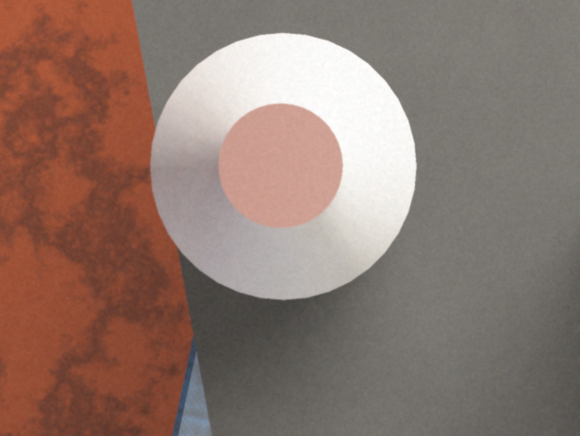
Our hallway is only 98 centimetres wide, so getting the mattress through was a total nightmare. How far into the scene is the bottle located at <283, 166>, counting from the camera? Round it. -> about 62 centimetres
